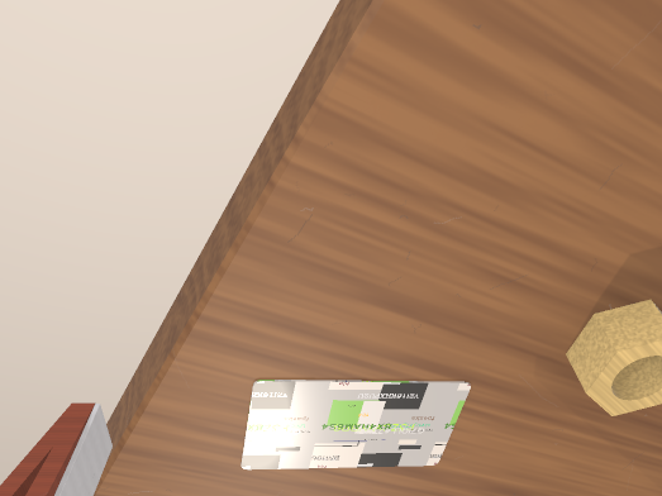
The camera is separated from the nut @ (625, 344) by 24.5 cm.
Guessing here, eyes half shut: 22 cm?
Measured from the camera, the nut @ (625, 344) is 24.5 cm away.
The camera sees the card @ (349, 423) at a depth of 28 cm.
